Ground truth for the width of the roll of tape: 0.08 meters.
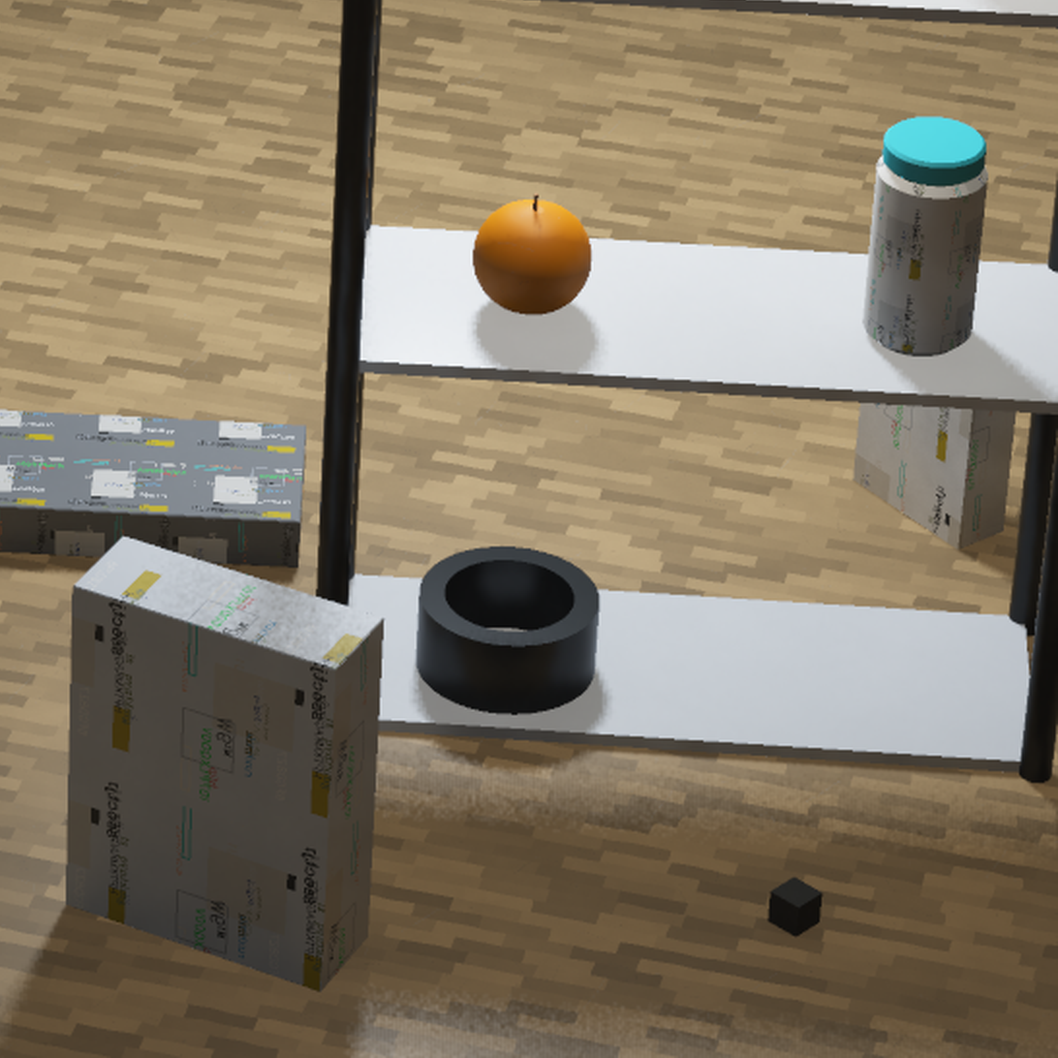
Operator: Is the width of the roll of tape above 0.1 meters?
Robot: No.
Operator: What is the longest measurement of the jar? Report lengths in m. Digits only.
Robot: 0.1
